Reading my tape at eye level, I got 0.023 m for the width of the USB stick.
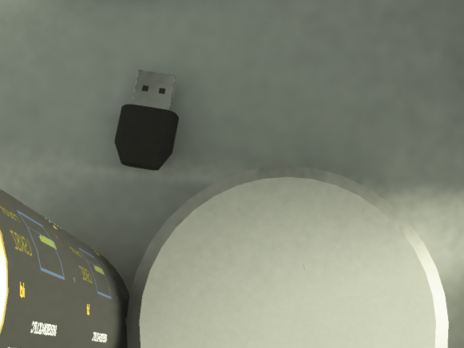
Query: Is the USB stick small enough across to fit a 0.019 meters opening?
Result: nope
